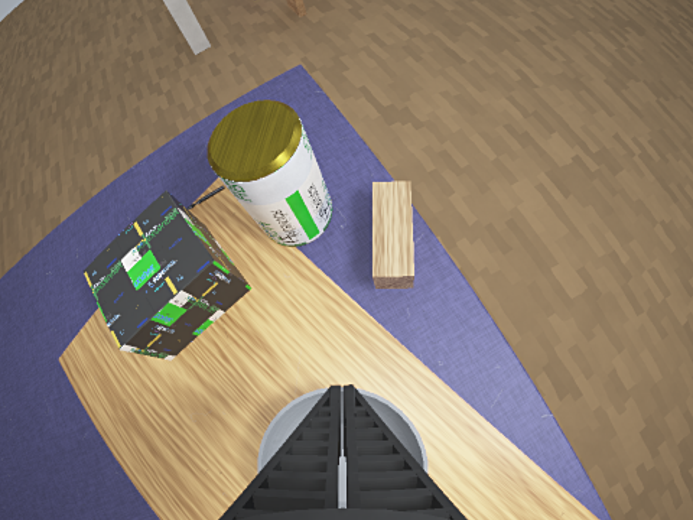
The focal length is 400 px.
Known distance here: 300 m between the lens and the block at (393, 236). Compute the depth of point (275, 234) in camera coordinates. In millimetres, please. 319 millimetres
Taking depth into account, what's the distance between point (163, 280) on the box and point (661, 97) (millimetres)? 1668 millimetres
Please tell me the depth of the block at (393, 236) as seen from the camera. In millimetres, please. About 299 millimetres, going by the photo. Is 300 m a typo?
